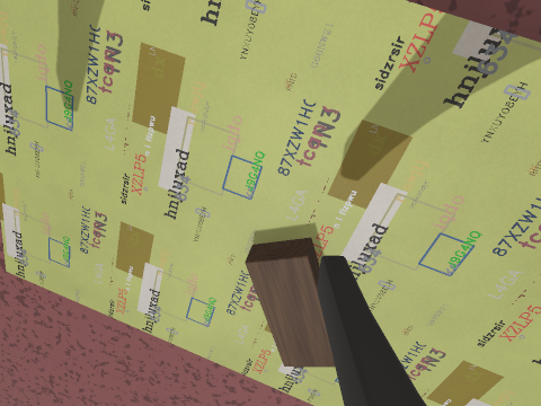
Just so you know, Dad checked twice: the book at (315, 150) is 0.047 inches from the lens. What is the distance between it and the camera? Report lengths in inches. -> It looks closer to 4.4 inches, so I'd double-check that 0.047 inches.
